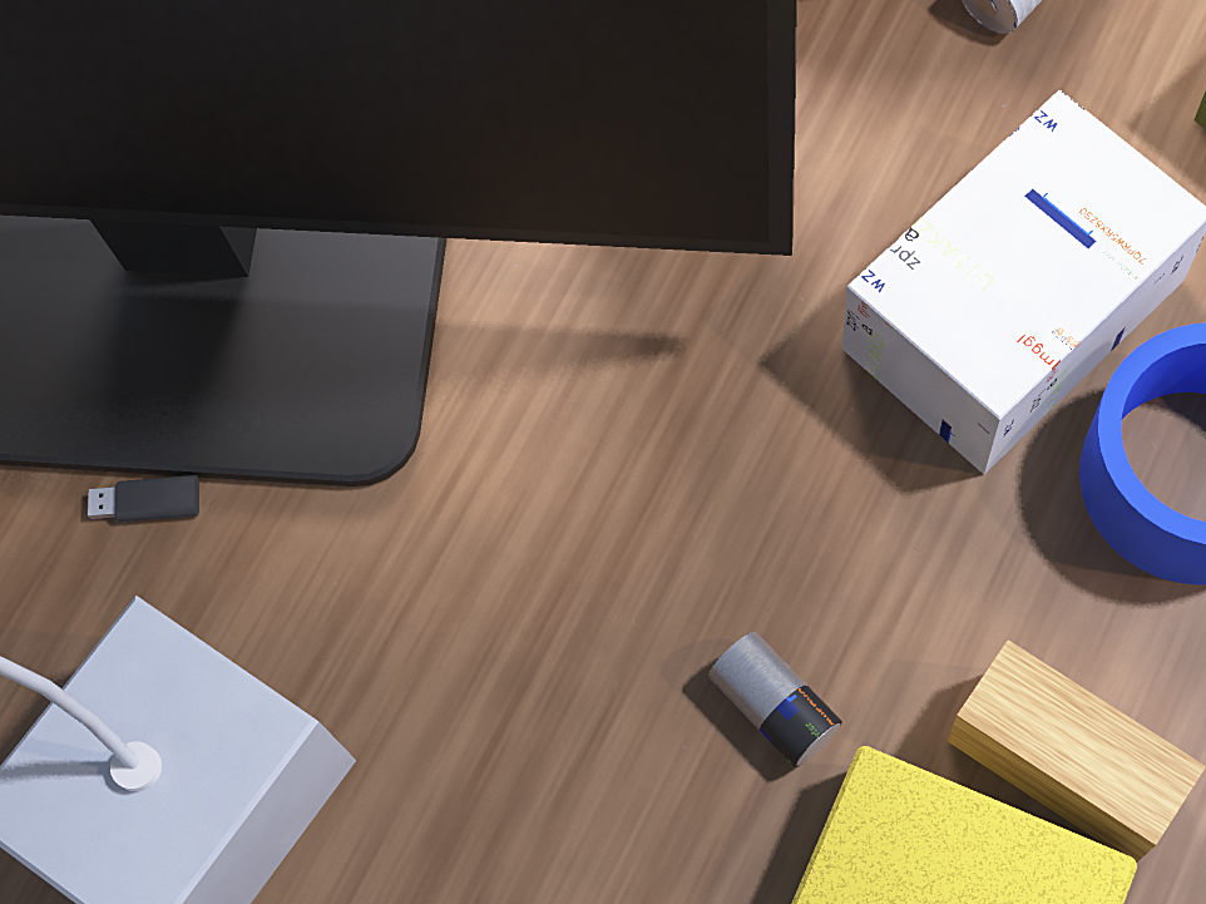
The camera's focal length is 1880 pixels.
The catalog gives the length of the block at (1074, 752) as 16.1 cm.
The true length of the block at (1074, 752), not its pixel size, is 16.1 cm.
